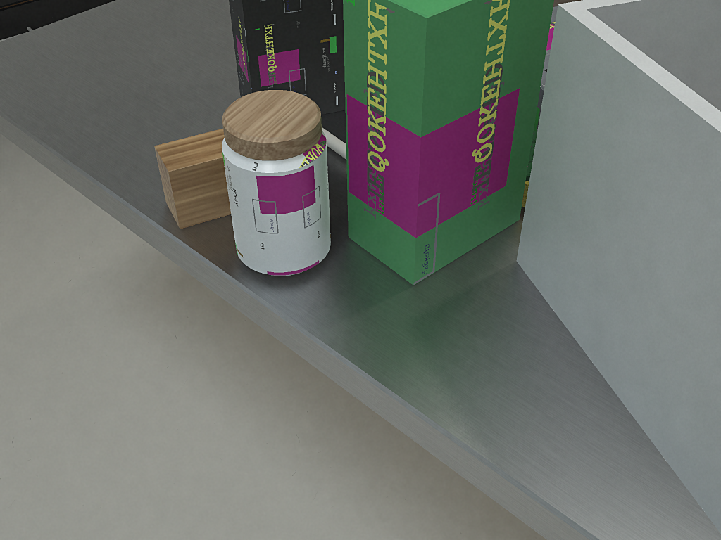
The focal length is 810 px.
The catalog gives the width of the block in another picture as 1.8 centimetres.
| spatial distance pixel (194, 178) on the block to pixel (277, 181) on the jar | 9.4 centimetres |
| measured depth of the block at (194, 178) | 52.1 centimetres |
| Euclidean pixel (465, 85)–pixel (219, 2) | 46.5 centimetres |
